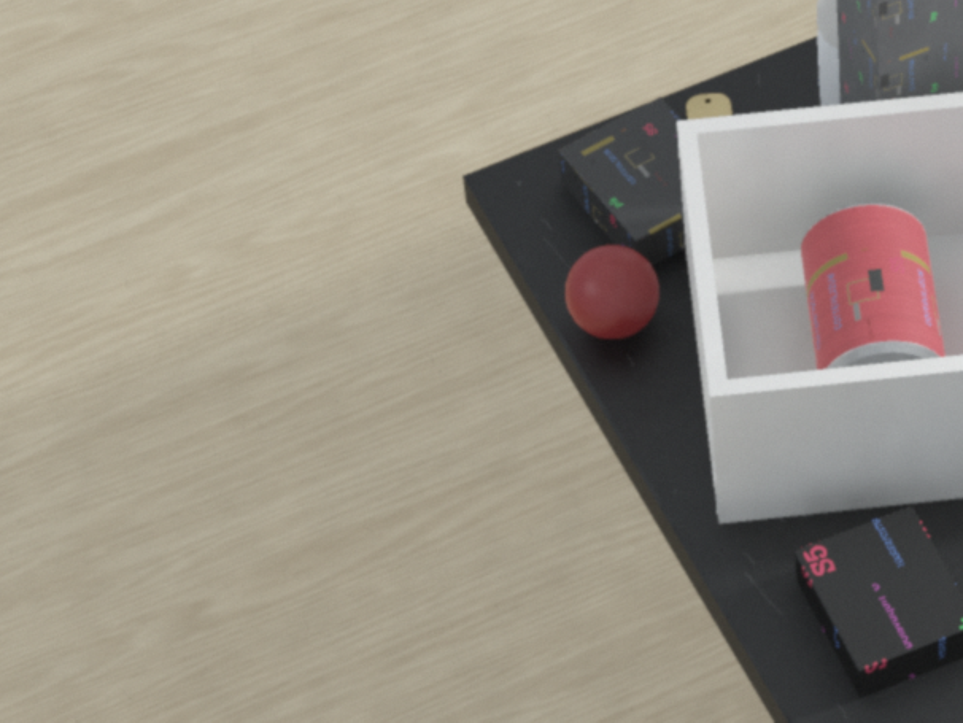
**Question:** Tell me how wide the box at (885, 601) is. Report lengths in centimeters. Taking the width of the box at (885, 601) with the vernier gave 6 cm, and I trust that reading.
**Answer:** 6 cm

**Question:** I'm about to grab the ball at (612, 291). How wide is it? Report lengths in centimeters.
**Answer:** 4 cm

